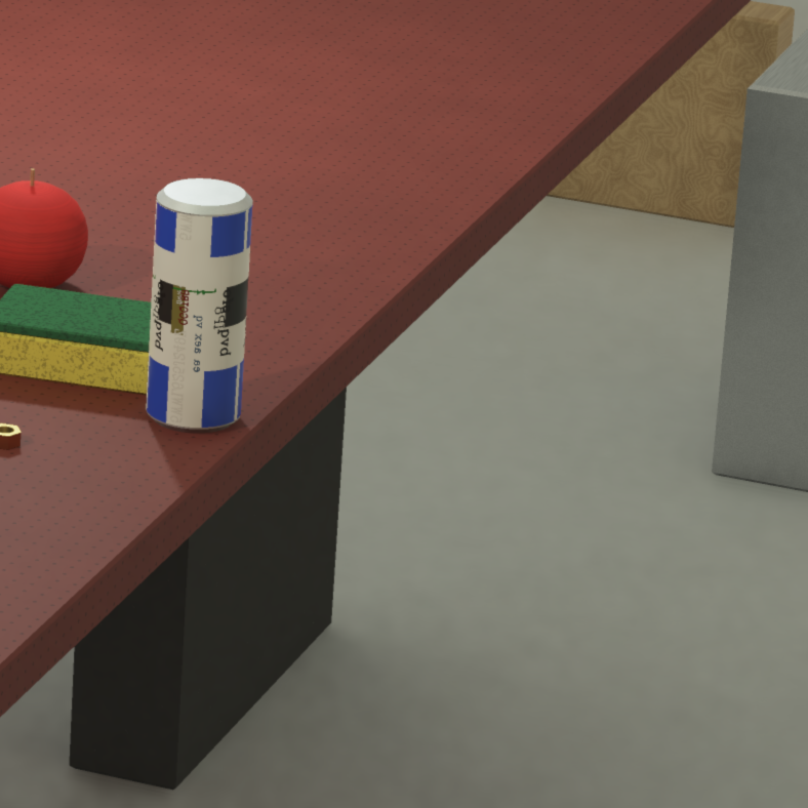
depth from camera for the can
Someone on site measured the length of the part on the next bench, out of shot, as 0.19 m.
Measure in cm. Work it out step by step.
Physical span ≈ 14.1 cm
Edge pixels: (192, 432), (205, 179)
Span in the image = √((205 - 192)² + (432 - 179)²) = 253 px
Focal length ≈ 5110 px
Distance = focal length × physical span / span in the image = 5110 × 14.1 / 253 = 284.8 cm
